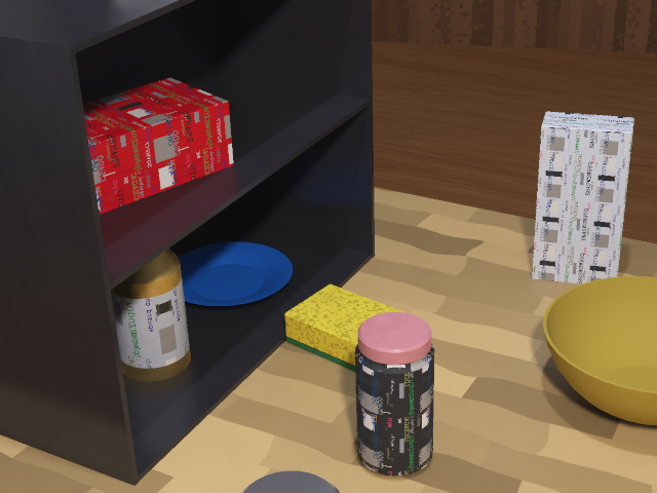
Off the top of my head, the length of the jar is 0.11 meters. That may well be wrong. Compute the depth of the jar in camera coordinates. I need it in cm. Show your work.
Real span ≈ 13.6 cm
Edges: (394, 312), (394, 476)
Span in the image = 476 - 312 = 164 px
Focal length ≈ 1080 px
Depth = focal length × real span / span in the image = 1080 × 13.6 / 164 = 89.6 cm
